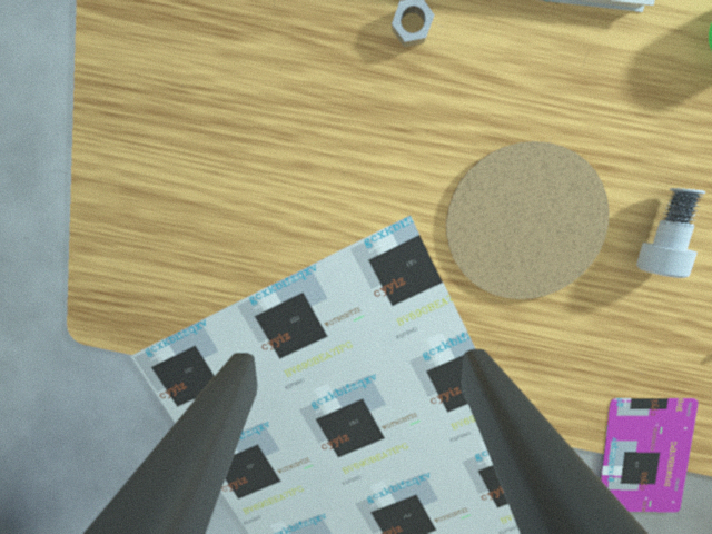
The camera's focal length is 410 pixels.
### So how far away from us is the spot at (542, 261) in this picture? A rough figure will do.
24 centimeters

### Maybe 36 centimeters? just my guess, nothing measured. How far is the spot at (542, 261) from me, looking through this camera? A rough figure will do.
24 centimeters

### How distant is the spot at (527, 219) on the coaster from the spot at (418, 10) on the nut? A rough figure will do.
13 centimeters

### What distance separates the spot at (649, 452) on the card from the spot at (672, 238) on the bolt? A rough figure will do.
15 centimeters

